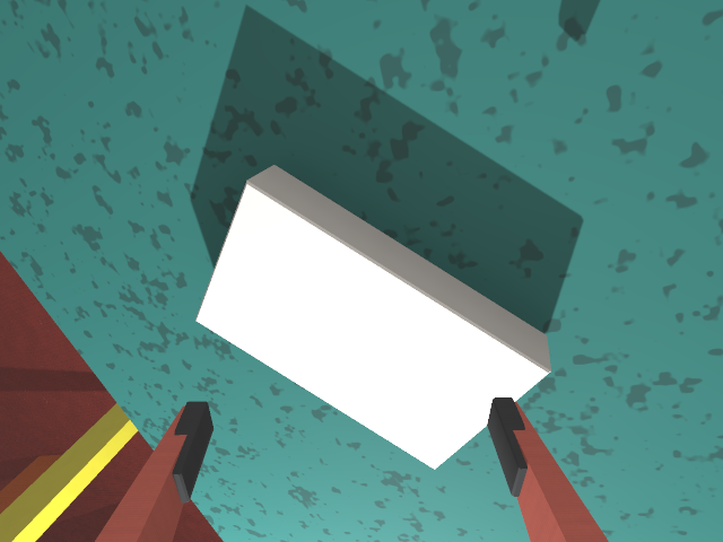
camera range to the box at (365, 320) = 6.4 inches
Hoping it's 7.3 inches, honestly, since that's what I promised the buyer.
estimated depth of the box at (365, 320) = 6.4 inches
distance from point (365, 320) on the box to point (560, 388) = 3.4 inches
